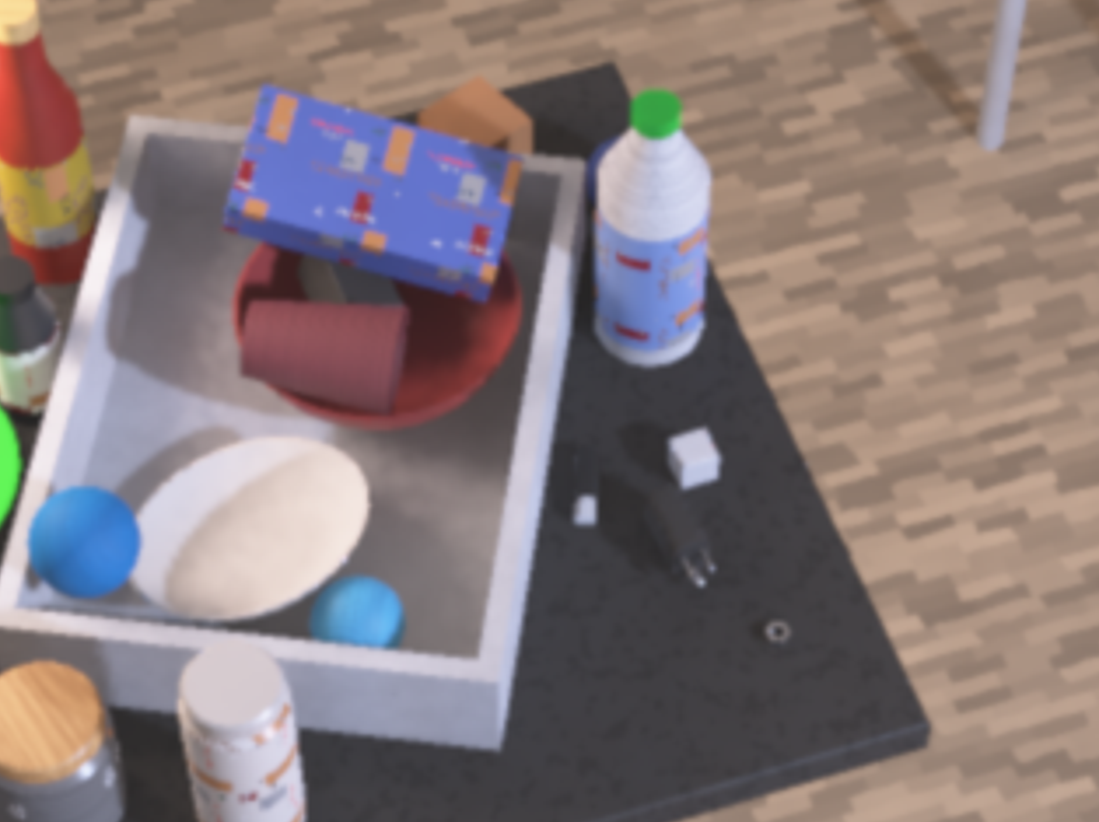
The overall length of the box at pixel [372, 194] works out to 0.17 metres.
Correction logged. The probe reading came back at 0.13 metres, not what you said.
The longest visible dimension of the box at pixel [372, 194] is 0.13 metres.
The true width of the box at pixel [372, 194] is 0.07 metres.
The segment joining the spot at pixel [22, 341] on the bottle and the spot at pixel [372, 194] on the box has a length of 0.18 metres.
